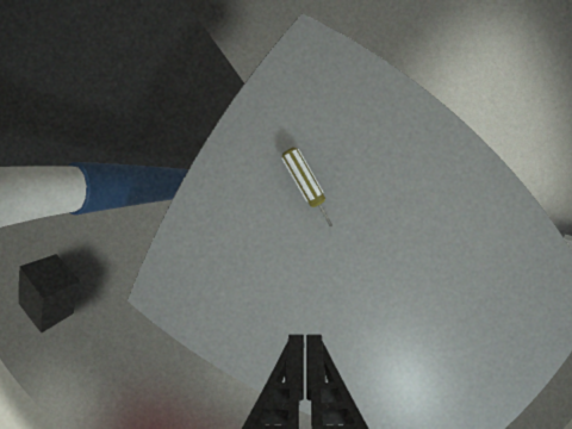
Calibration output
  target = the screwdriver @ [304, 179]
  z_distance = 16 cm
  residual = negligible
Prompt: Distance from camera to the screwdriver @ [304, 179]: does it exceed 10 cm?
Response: Yes

